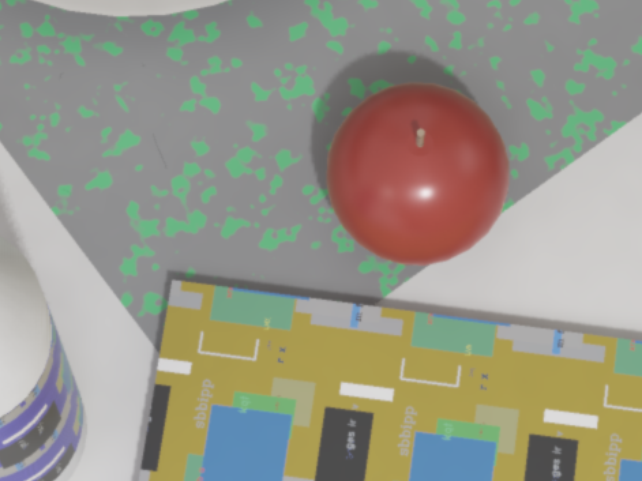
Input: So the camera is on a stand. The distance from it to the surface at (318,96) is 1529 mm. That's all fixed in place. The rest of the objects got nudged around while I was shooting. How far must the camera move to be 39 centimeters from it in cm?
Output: 113.9 centimeters
